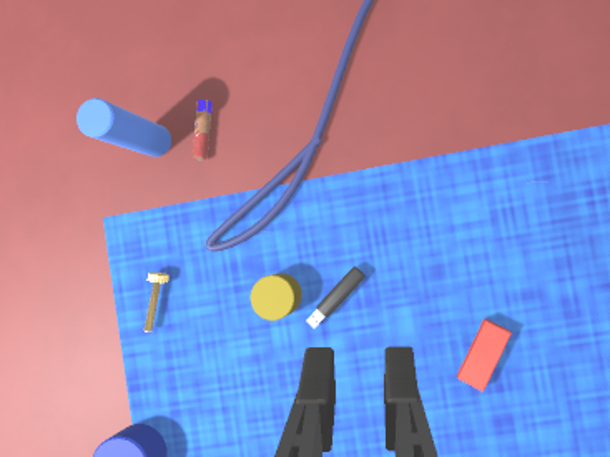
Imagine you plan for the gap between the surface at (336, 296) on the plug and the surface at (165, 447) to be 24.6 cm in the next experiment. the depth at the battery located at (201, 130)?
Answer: 35.9 cm.
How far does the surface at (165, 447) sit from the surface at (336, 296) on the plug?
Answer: 17.7 cm.
